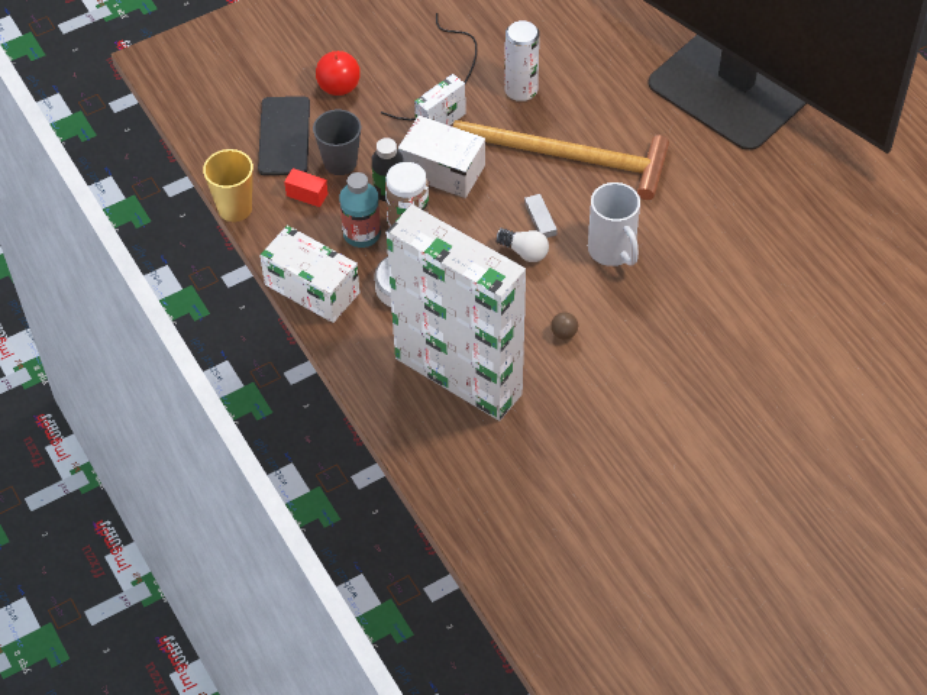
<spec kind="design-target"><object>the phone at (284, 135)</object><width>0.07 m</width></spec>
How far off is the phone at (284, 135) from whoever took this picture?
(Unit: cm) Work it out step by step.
Physical span: about 7.5 cm
Opposite edges: (259, 134), (307, 136)
Apparent span = sqrt((307 - 259)^2 + (136 - 134)^2) = 48 px
Focal length: about 1870 px
Distance = focal length * physical span / apparent span = 1870 * 7.5 / 48 = 292.2 cm
